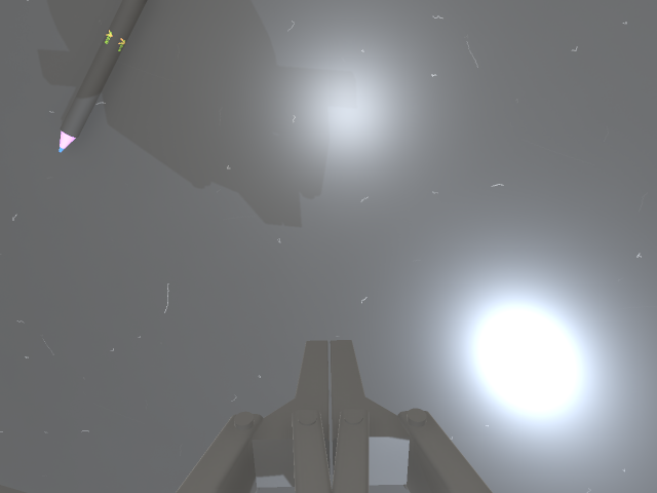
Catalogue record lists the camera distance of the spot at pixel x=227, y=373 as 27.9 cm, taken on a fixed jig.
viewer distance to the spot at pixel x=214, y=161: 24.6 cm
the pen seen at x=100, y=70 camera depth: 23.4 cm
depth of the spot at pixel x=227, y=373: 27.9 cm
